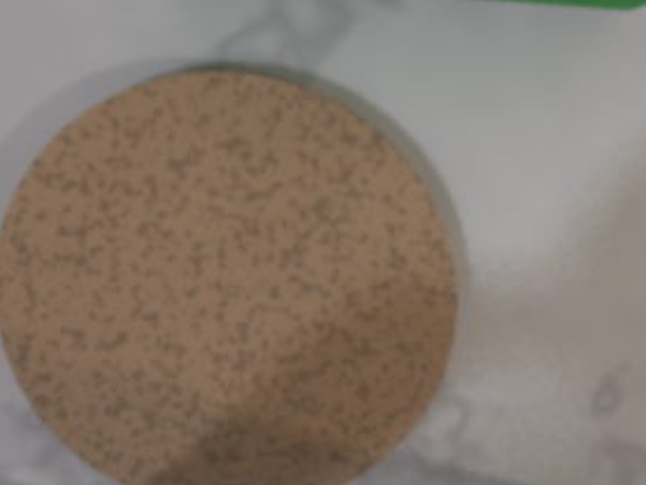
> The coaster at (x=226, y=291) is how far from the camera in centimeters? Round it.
14 cm
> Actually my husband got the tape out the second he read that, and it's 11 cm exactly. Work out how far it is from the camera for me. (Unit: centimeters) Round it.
11 cm
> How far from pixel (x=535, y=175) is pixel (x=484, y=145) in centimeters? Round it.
1 cm
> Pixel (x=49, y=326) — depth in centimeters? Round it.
11 cm
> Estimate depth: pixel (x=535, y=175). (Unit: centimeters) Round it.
10 cm
